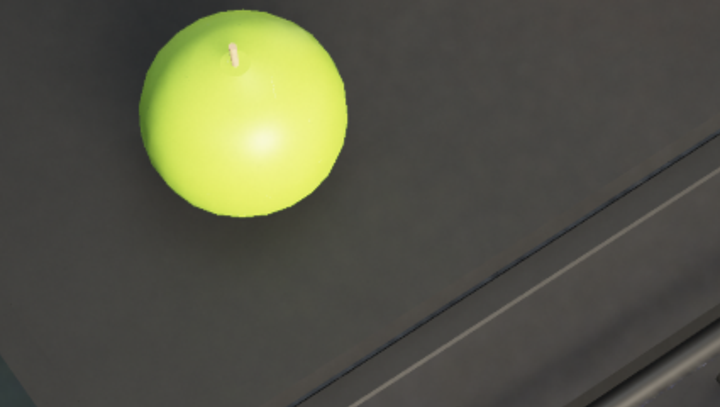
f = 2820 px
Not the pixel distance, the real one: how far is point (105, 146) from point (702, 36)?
20.6 centimeters
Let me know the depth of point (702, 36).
96.2 centimeters
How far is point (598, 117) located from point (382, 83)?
7.5 centimeters
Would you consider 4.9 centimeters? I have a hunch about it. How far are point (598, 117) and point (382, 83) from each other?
7.5 centimeters
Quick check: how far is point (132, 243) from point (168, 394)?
5.7 centimeters
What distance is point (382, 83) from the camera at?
95.9 centimeters
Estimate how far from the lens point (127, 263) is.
93 centimeters
